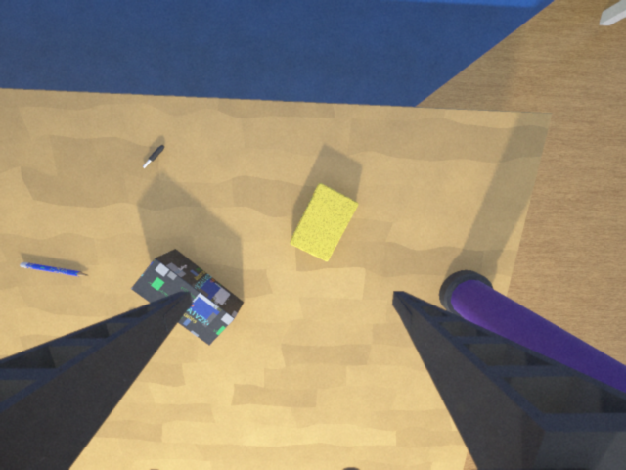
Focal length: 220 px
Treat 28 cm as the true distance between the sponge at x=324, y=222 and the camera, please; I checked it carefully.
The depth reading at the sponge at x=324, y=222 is 28 cm.
